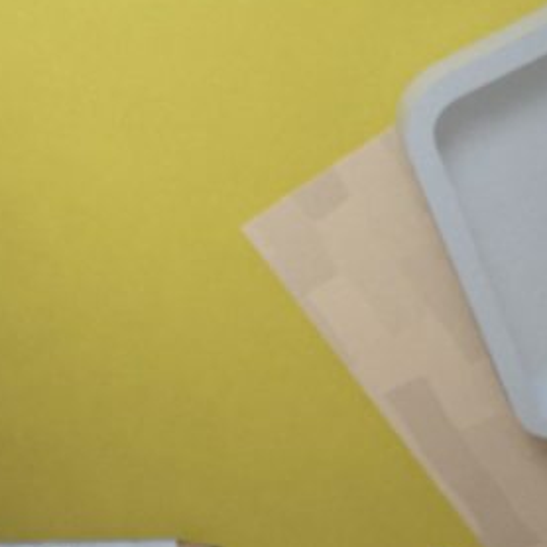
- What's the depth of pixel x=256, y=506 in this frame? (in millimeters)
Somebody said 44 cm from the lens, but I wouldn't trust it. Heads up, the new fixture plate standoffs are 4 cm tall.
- approximately 278 millimeters
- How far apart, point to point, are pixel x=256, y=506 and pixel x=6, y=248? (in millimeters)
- approximately 144 millimeters
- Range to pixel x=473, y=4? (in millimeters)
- approximately 199 millimeters
